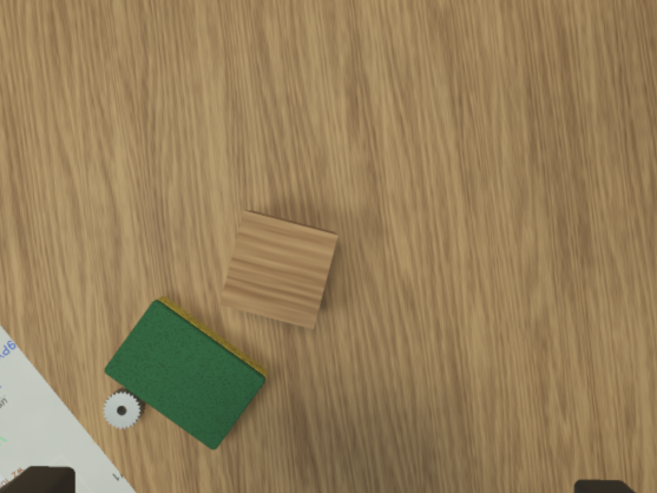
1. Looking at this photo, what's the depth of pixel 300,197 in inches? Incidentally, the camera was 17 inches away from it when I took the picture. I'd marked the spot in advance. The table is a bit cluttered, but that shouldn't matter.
No need to estimate: it's 17 inches.
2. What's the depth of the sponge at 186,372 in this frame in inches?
It's 16 inches away.
